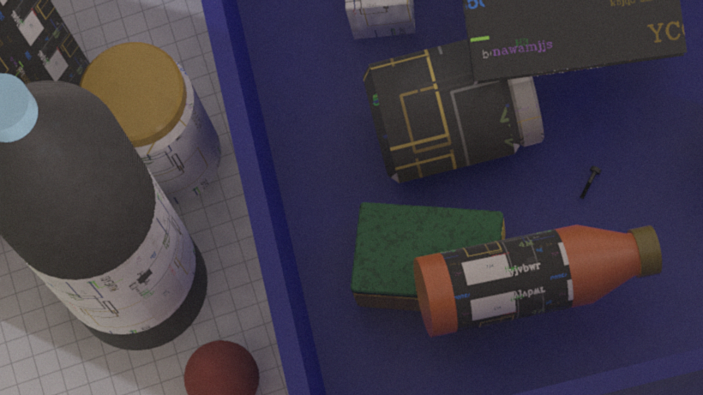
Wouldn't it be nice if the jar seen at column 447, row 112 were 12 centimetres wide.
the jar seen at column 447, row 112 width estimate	9.9 centimetres
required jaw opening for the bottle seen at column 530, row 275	4.7 centimetres
